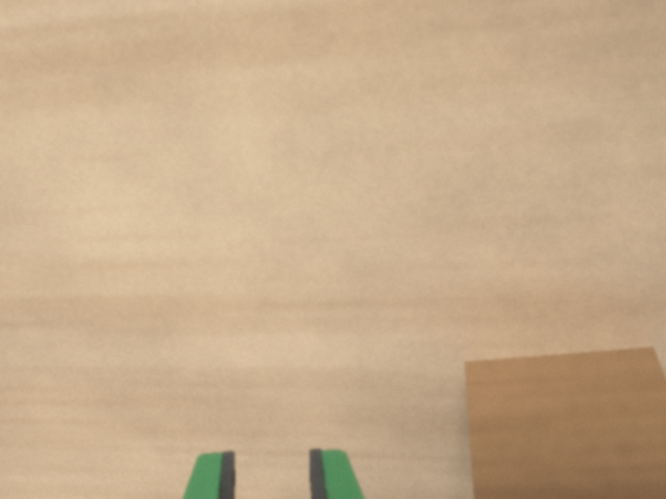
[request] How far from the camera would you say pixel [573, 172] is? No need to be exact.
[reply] Depth: 11 cm.
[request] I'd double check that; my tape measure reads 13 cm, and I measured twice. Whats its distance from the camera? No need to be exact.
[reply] I'll go with the given 13 cm.
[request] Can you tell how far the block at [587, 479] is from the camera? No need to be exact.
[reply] Depth: 13 cm.
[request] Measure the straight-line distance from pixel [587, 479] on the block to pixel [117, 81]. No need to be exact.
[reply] It comes to 11 cm.
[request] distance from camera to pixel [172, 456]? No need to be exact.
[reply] The depth is 19 cm.
